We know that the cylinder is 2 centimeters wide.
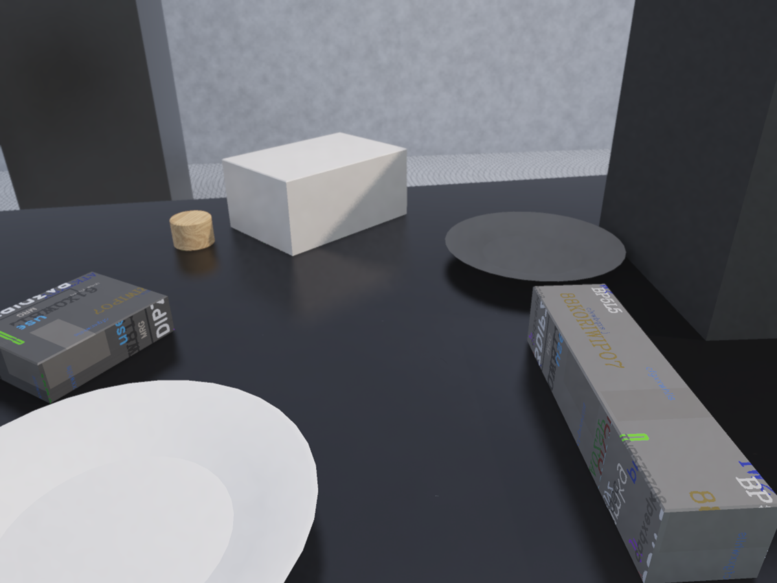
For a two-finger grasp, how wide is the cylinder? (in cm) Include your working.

Actual size ~ 2.0 cm (your figure)
There's nothing to calculate: the width is 2.0 cm.
